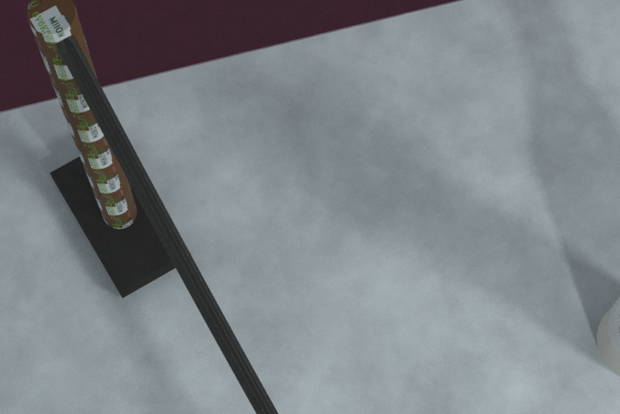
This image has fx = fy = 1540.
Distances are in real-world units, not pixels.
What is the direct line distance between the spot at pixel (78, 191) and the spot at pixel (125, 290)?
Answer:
Roughly 3.2 inches.
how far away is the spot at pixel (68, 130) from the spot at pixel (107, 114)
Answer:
It's about 13.9 inches.
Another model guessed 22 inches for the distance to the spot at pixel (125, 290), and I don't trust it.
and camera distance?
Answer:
That's 43.3 inches.
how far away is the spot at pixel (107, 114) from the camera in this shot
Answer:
It's about 31.6 inches away.
